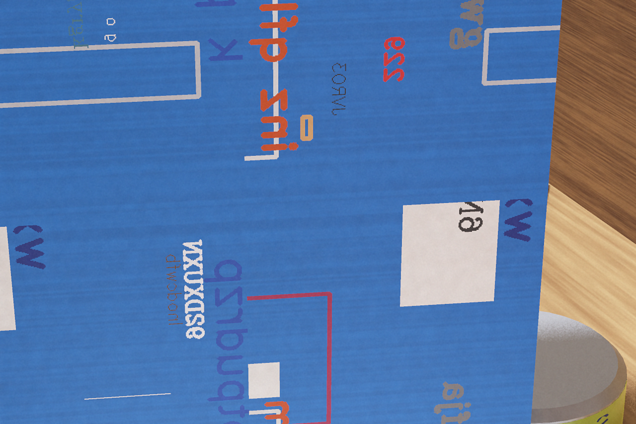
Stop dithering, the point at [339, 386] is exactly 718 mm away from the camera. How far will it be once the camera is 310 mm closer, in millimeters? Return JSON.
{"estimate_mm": 408}
